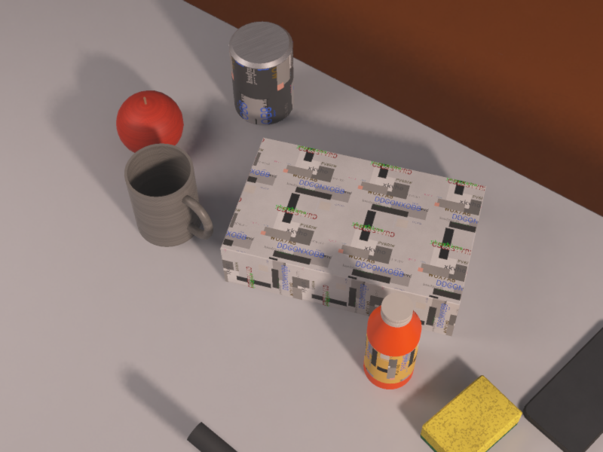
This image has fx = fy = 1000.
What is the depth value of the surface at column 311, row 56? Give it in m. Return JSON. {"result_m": 2.426}
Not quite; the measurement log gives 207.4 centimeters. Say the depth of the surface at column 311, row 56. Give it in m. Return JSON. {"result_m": 2.074}
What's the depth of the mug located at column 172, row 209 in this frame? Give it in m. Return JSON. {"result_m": 0.914}
